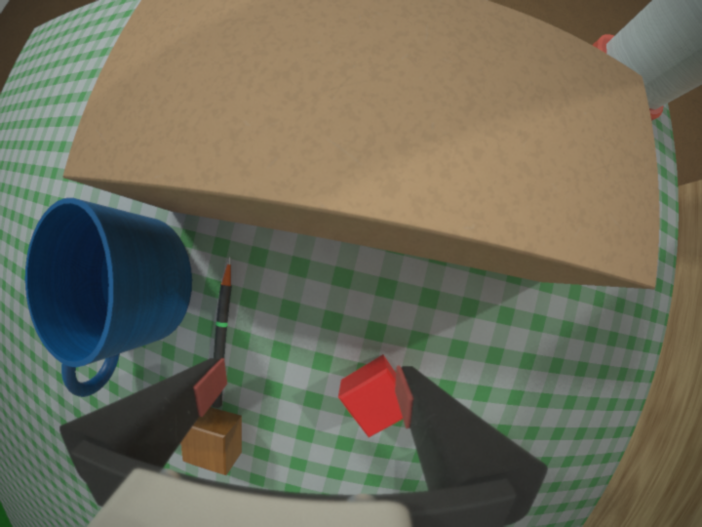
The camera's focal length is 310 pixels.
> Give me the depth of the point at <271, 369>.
7.2 inches.
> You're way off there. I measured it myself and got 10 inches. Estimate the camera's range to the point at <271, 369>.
10 inches.
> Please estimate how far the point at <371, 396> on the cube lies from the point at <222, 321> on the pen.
5.4 inches.
